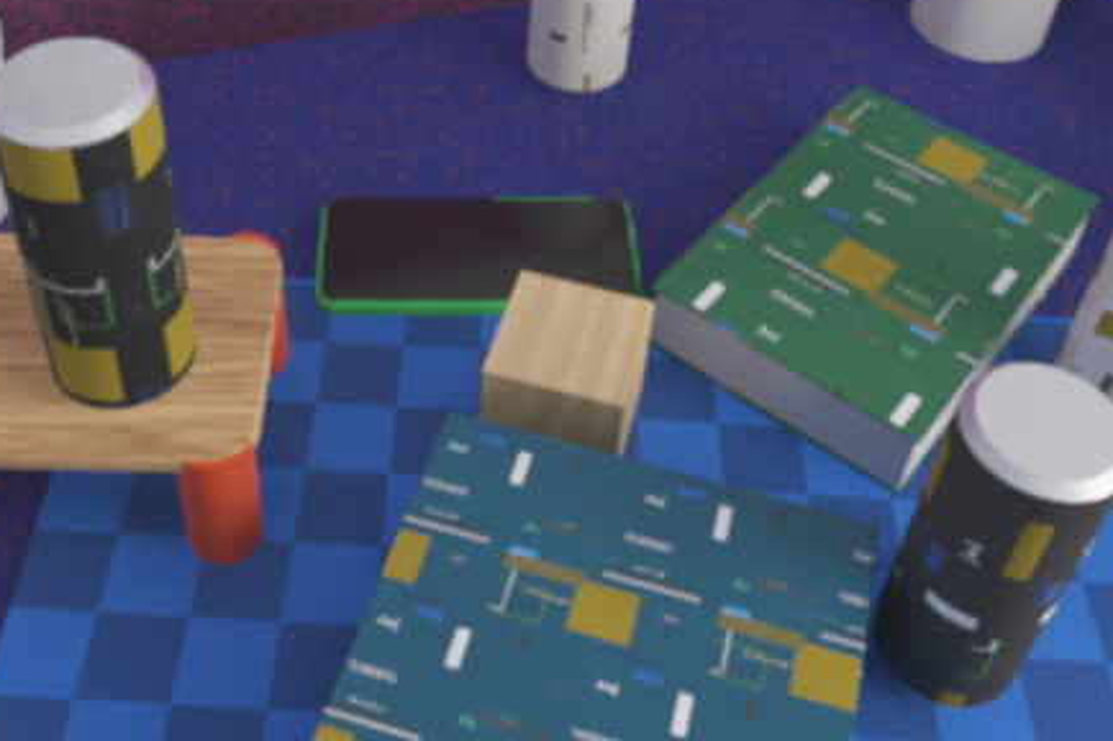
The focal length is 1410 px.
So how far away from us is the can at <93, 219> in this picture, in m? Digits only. 0.445
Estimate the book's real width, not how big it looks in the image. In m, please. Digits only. 0.129
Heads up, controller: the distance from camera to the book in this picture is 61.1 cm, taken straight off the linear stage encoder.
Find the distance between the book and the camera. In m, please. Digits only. 0.611
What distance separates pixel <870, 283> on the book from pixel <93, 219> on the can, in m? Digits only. 0.334
